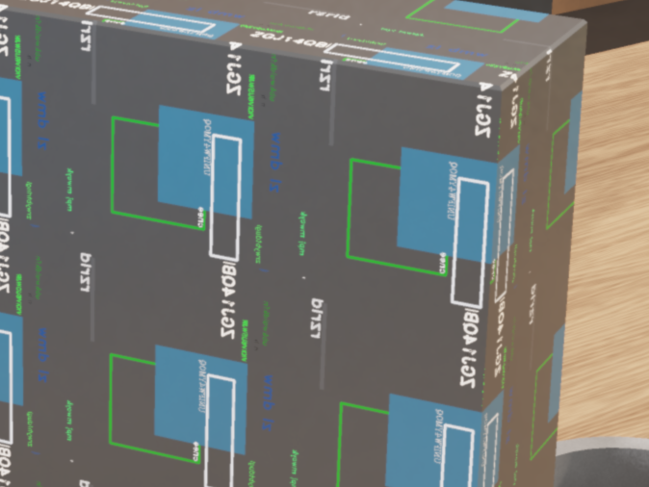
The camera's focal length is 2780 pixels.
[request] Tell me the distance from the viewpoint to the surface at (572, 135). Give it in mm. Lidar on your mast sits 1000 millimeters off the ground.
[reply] 645 millimeters
